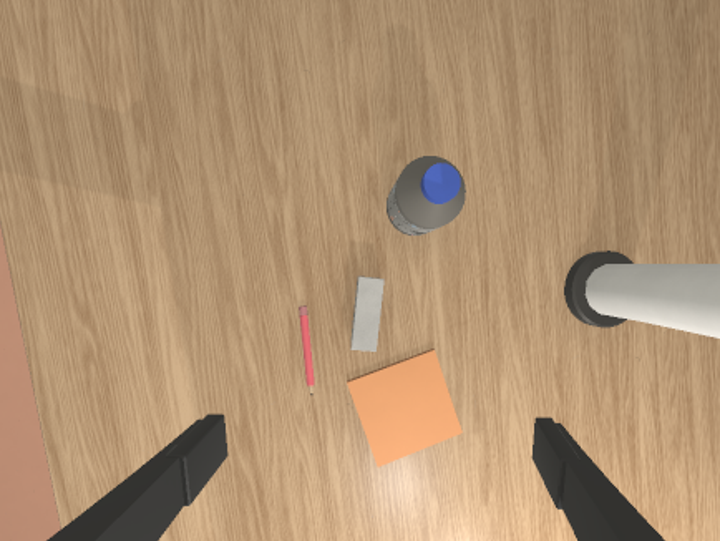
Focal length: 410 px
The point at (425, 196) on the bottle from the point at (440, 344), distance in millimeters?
about 193 millimetres
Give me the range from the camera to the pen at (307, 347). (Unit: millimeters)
about 448 millimetres
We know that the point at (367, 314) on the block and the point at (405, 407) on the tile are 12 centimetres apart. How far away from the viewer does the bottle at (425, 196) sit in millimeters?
about 336 millimetres
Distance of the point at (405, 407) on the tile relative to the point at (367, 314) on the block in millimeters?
120 millimetres
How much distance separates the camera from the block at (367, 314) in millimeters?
about 416 millimetres
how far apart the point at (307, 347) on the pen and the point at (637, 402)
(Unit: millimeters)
about 408 millimetres
